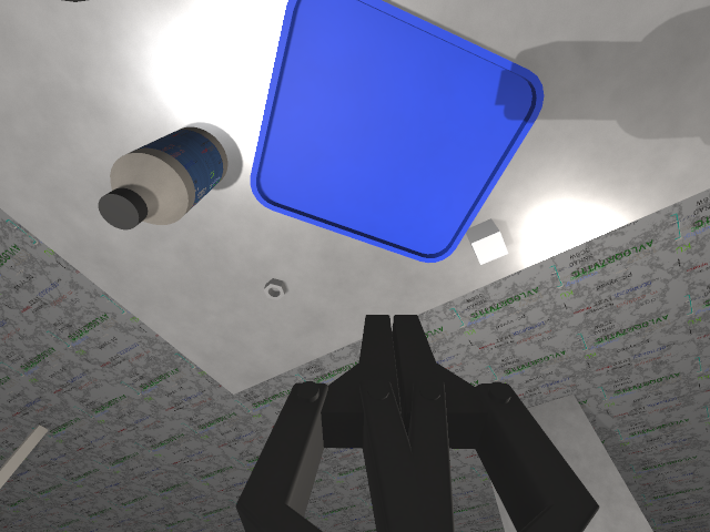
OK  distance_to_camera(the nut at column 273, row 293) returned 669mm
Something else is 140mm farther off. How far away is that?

809mm

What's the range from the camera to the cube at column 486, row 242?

About 551mm

